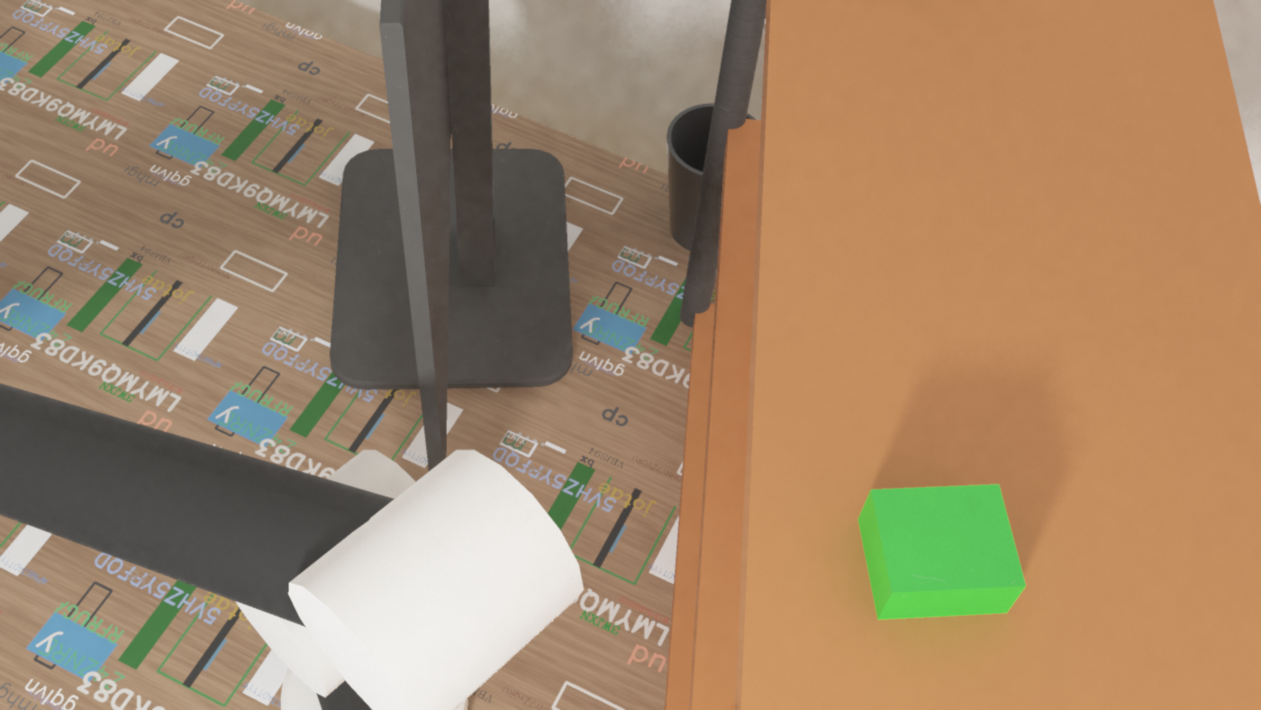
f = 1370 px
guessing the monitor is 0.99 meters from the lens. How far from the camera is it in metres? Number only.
0.996

